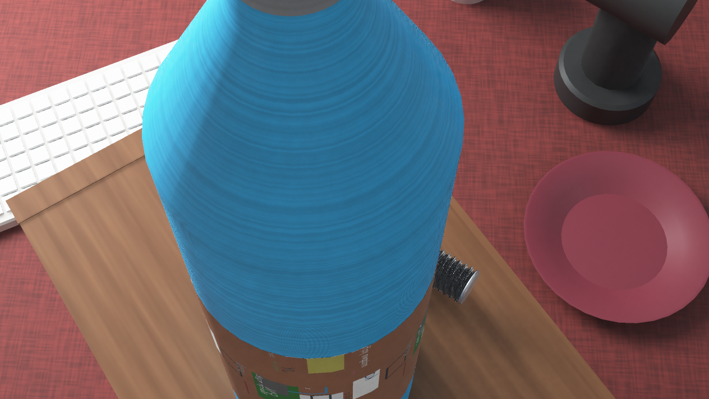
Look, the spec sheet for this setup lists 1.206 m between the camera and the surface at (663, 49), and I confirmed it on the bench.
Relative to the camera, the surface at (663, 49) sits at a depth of 1.206 m.
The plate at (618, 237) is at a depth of 1.081 m.
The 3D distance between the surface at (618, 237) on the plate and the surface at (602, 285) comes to 0.065 m.
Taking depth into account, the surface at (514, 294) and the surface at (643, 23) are 0.512 m apart.
